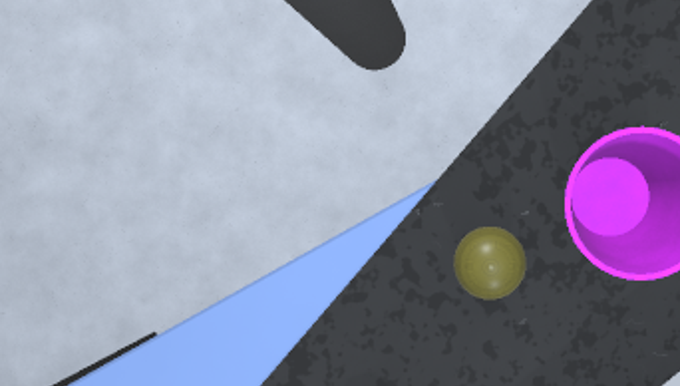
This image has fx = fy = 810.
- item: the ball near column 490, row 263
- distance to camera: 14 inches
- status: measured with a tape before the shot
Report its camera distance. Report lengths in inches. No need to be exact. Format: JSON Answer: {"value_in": 14}
